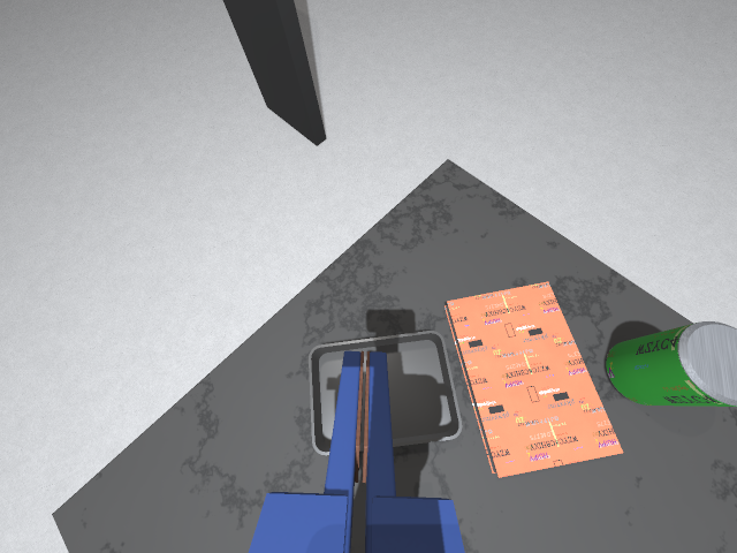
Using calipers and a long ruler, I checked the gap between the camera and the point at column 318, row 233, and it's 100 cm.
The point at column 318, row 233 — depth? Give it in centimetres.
100 centimeters.
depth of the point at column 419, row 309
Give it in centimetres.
30.3 centimeters.
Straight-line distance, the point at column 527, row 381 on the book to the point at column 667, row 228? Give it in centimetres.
104.9 centimeters.
